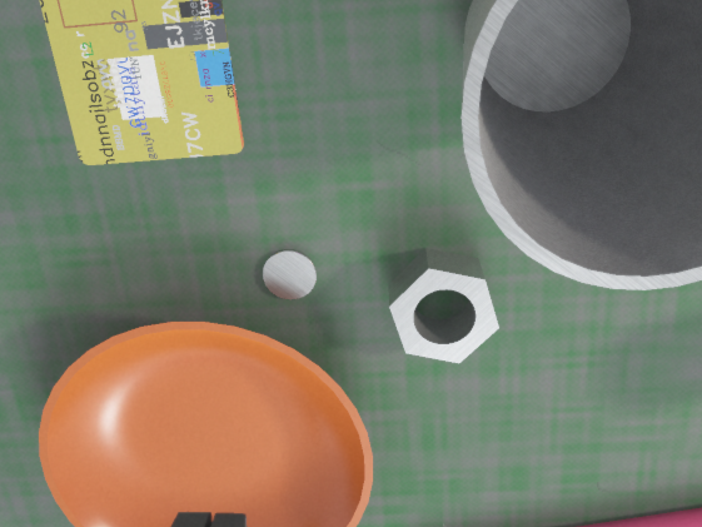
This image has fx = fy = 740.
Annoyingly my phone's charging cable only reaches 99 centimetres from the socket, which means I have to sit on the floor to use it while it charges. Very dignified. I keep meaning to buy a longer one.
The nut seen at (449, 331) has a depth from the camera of 25.3 centimetres.
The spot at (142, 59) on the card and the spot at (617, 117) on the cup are 14.1 centimetres apart.
